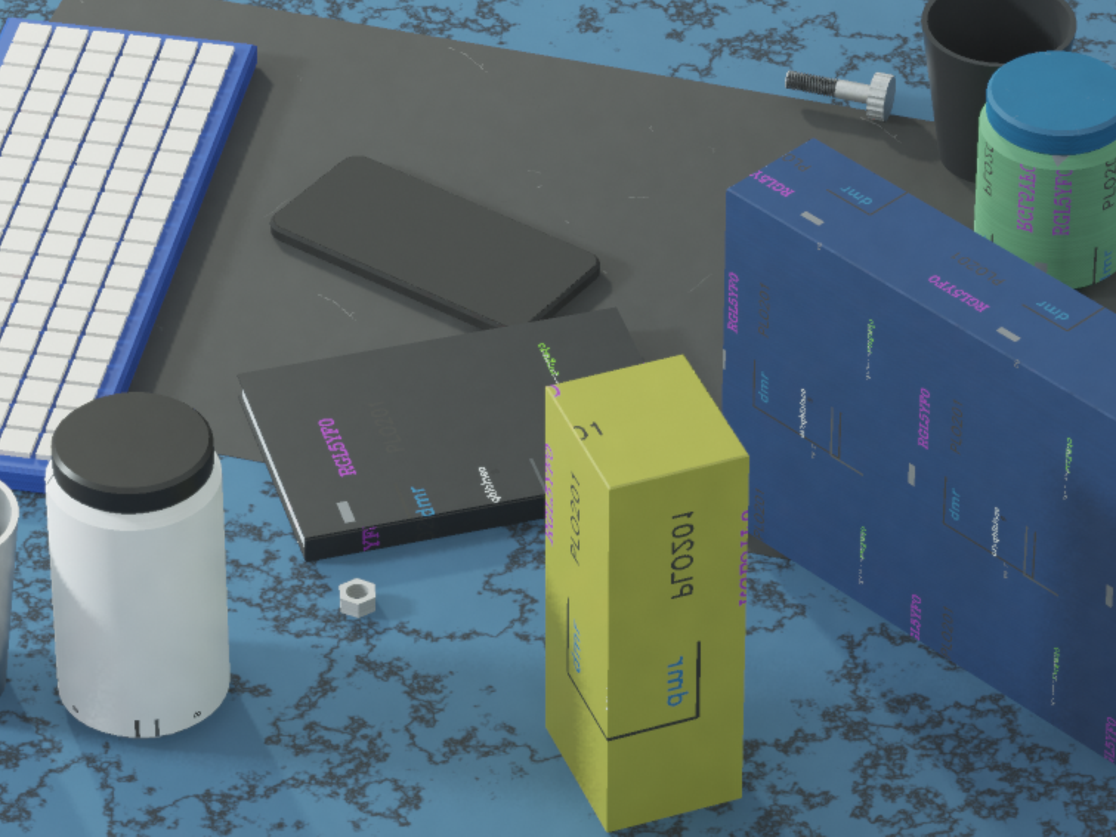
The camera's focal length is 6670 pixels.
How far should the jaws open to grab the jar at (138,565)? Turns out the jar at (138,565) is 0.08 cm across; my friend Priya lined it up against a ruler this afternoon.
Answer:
About 0.08 m, going by the photo. Is 0.08 cm a typo?
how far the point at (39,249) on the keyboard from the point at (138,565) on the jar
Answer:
0.37 m
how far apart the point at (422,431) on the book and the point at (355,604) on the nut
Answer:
0.12 m
